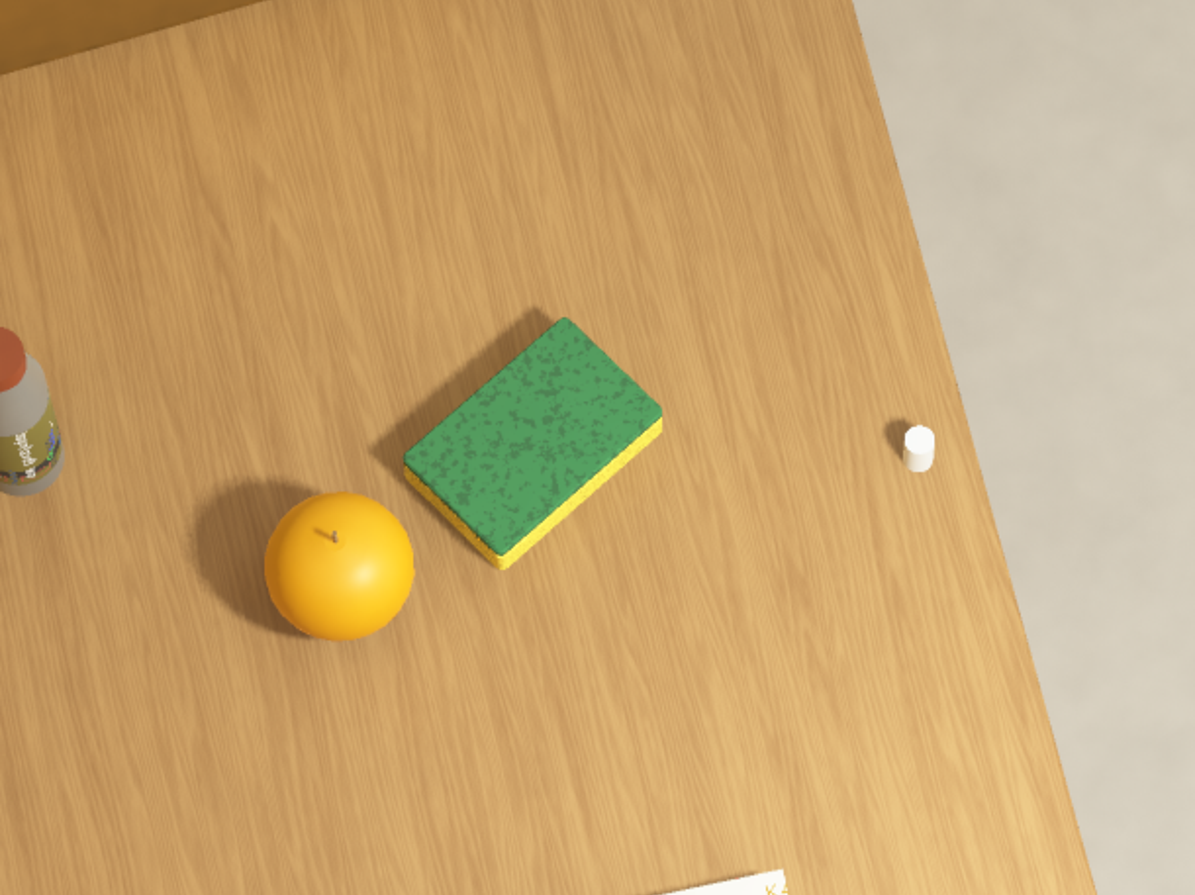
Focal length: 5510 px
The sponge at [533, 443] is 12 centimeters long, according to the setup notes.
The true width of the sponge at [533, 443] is 8 centimeters.
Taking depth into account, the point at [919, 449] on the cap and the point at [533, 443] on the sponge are 20 centimeters apart.
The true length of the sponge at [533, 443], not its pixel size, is 12 centimeters.
